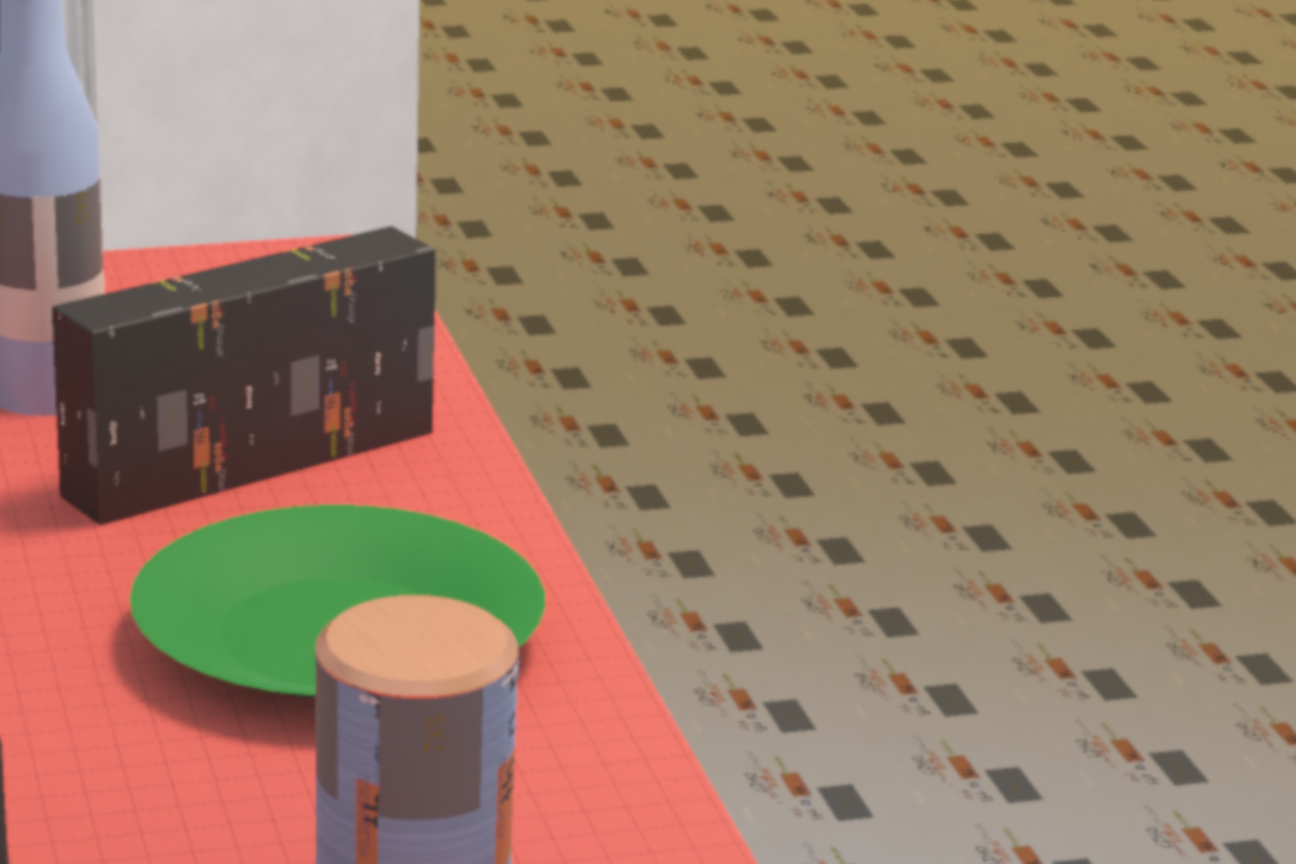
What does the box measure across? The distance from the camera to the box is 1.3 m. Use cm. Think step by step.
Distance = 130.0 cm (from the question)
Opposite edges: (222, 265), (272, 476)
Size in pixels = √((272 − 222)² + (476 − 265)²) = 217 px
Focal length ≈ 3260 px
True size = distance × size in pixels / focal length = 130.0 × 217 / 3260 = 8.7 cm
